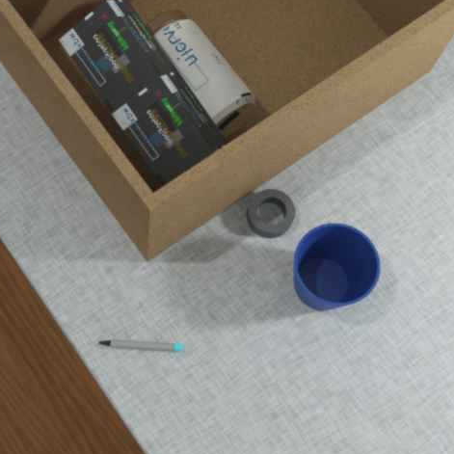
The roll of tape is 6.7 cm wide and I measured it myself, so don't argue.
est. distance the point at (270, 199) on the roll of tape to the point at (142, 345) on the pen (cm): 28.2
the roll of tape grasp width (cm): 6.7
